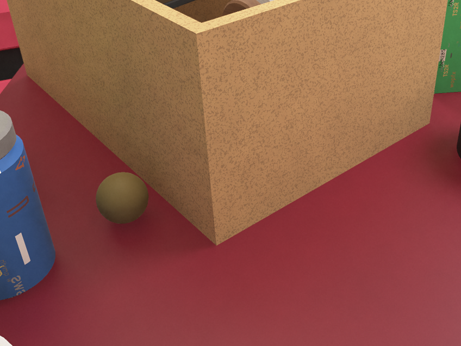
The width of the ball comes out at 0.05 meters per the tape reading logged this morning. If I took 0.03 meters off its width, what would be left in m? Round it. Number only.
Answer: 0.02
